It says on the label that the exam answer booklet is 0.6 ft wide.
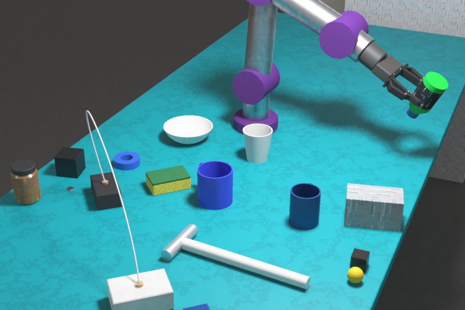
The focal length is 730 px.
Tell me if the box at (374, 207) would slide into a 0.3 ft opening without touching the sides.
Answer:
No
